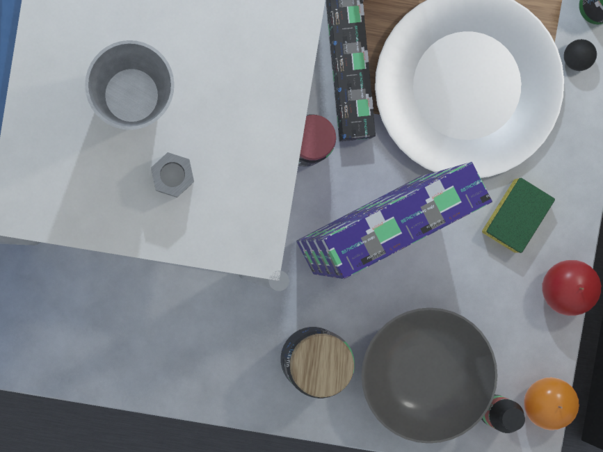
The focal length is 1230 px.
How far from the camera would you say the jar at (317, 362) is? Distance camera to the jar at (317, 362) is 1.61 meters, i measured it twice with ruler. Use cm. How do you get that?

Distance from the camera = 161.0 cm (from the question)
There's nothing to calculate: the depth is 161.0 cm.
